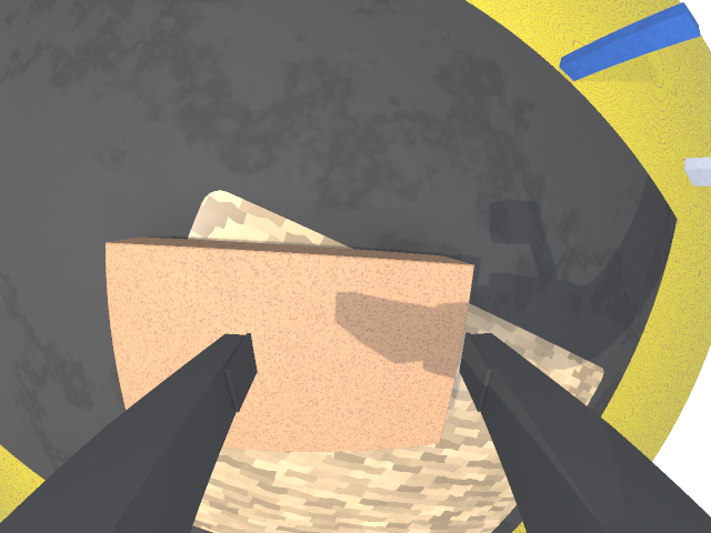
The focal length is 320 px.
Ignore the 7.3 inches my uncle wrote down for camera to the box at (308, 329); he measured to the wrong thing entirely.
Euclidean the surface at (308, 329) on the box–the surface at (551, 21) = 78.9 inches
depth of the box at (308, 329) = 6.6 inches
